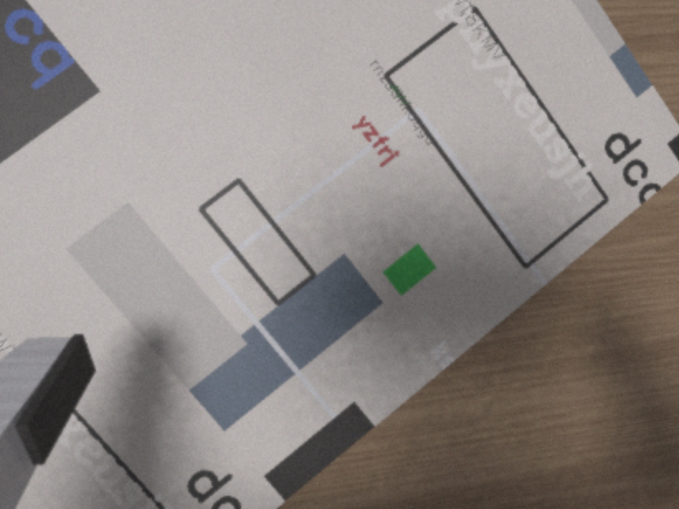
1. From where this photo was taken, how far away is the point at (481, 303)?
14.8 centimeters
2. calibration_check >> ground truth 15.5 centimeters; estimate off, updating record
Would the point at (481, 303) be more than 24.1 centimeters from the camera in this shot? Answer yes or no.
no
